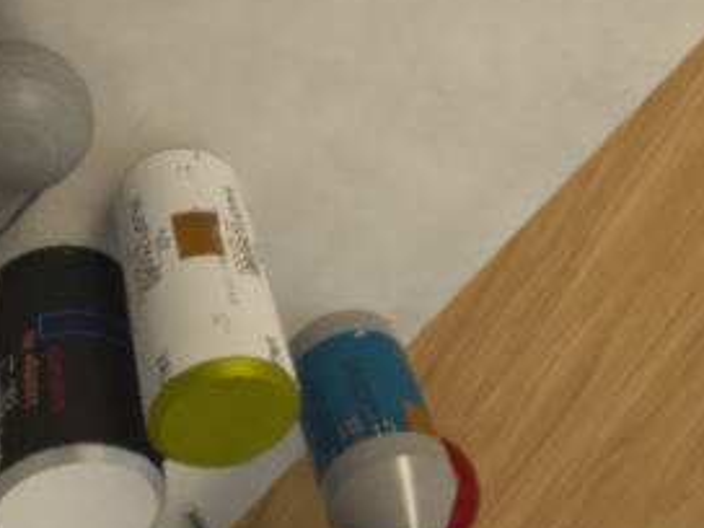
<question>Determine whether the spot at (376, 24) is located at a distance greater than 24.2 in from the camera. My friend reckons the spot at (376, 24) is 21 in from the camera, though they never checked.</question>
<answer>No</answer>
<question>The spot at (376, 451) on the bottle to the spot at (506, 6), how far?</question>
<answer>7.8 in</answer>
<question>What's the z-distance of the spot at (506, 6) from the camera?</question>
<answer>18.2 in</answer>
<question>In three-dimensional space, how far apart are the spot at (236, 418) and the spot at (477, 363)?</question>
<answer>9.8 in</answer>
